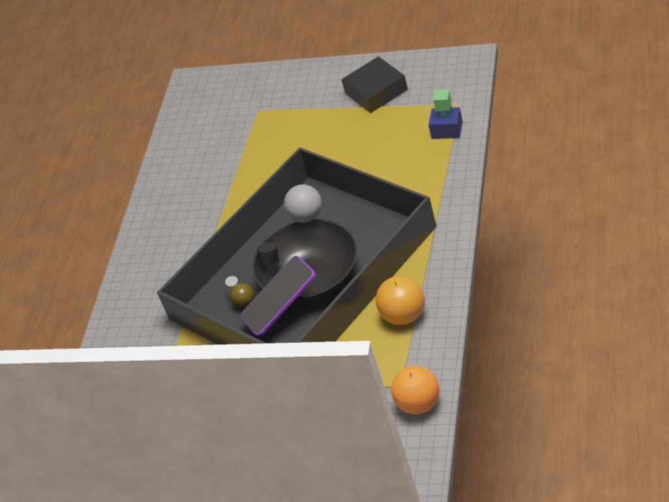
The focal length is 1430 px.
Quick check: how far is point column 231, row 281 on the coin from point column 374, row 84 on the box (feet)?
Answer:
around 1.8 ft
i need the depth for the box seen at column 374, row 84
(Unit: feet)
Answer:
around 9.1 ft
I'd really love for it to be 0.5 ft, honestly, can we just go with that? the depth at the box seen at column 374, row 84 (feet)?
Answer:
around 9.1 ft
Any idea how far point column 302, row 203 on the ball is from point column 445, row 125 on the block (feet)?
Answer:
around 1.1 ft
